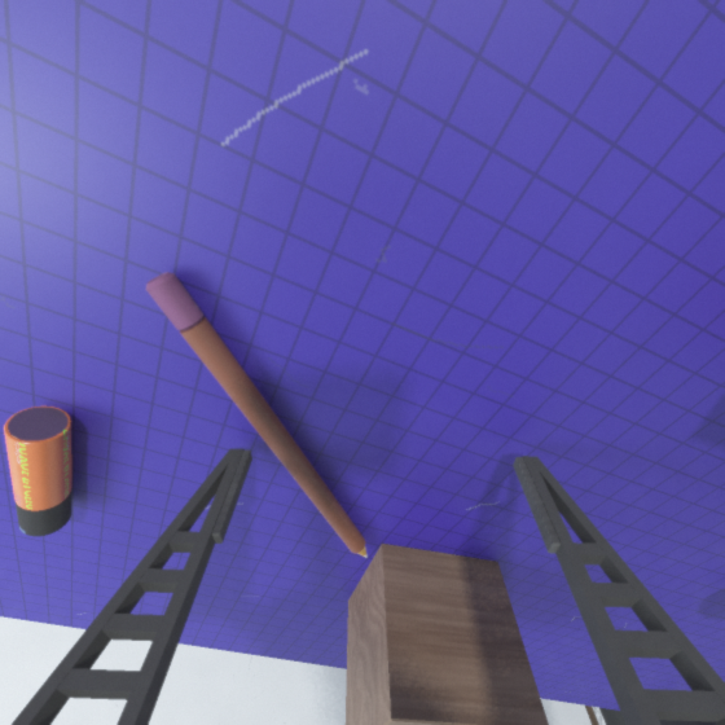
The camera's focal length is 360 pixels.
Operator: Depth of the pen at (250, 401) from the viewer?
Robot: 0.1 m
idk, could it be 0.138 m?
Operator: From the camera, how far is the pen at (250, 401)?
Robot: 0.1 m
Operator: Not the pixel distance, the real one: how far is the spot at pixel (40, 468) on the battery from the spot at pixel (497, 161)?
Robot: 0.144 m
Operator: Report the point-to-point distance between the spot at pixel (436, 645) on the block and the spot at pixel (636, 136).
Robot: 0.156 m
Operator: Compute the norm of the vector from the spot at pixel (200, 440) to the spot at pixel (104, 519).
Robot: 0.065 m
